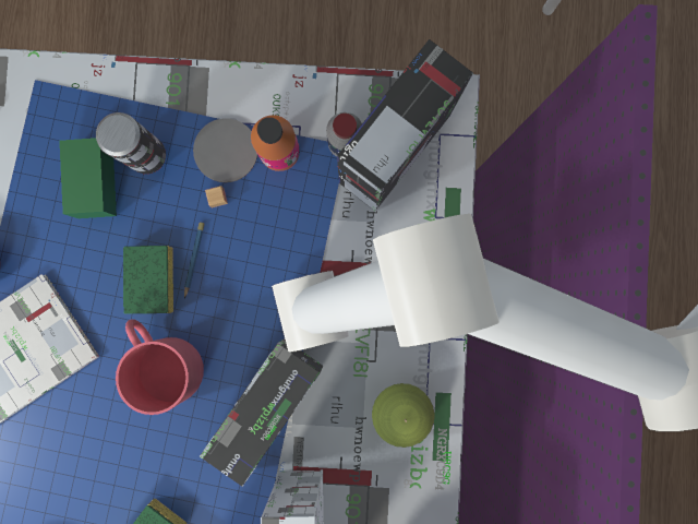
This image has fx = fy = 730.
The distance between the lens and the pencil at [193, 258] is 99.8 centimetres.
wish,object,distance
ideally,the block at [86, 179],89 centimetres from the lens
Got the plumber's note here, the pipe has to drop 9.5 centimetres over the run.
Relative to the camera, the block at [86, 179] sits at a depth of 95.6 centimetres.
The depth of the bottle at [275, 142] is 89.2 centimetres.
